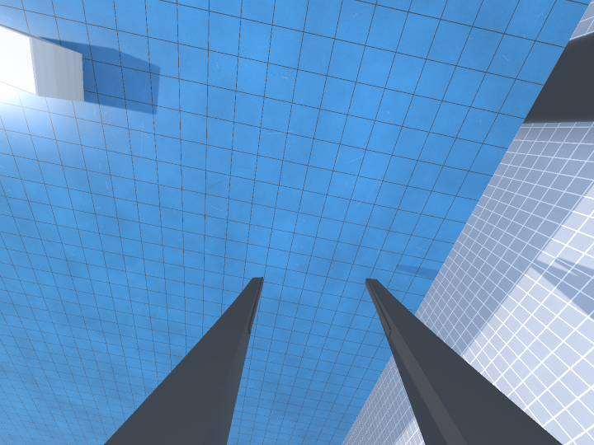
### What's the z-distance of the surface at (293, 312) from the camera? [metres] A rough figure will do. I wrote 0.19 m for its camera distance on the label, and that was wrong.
Roughly 0.23 m.

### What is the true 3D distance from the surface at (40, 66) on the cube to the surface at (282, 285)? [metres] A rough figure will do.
Roughly 0.23 m.

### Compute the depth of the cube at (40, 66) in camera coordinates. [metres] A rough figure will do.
Roughly 0.13 m.

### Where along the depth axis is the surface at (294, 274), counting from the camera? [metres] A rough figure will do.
Roughly 0.21 m.

